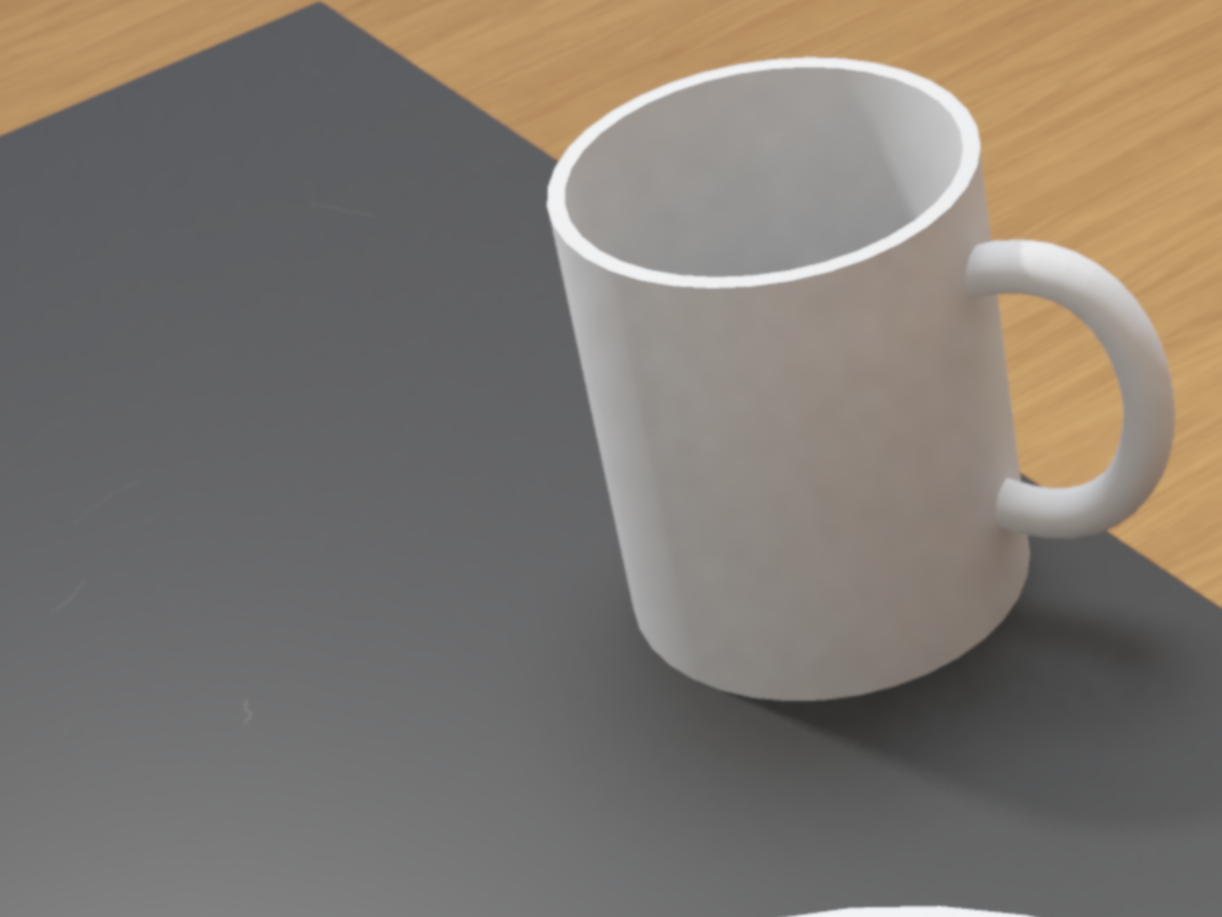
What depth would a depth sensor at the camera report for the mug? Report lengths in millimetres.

About 606 millimeters.

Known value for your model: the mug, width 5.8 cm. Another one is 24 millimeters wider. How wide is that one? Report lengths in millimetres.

82 millimeters.

